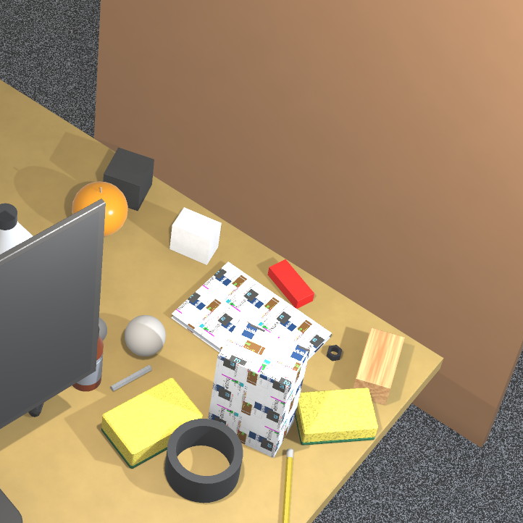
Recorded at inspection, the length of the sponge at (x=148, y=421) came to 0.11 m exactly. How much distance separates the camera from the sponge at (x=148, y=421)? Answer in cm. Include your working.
Actual size ≈ 11.0 cm (as stated)
Opposite edges: (111, 444), (191, 400)
Apparent size = √((191 − 111)² + (444 − 400)²) = 91 px
Focal length ≈ 1710 px
Distance from the camera = focal length × actual size ÷ apparent size = 1710 × 11.0 ÷ 91 = 206.7 cm
